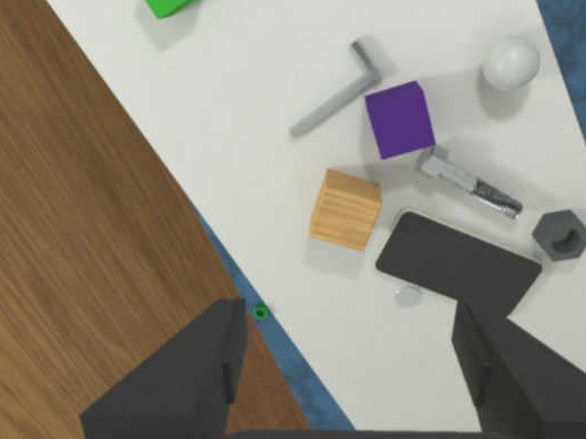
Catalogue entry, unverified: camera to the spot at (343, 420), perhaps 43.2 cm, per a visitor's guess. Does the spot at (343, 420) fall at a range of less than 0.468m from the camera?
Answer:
no
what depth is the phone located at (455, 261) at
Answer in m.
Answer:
The camera sees the phone located at (455, 261) at a depth of 0.441m.
